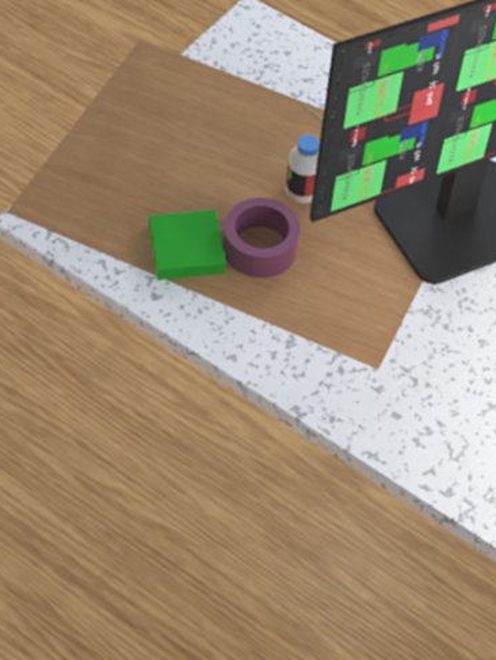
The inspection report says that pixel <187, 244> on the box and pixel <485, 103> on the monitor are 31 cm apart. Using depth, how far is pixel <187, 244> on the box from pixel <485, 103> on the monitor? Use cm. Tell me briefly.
I get 31 cm.
